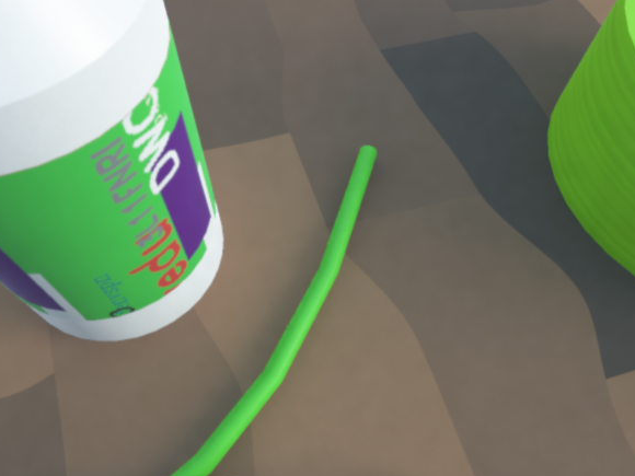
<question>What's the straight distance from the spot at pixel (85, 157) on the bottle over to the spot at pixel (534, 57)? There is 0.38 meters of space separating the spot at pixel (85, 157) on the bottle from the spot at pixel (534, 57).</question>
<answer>0.38 meters</answer>
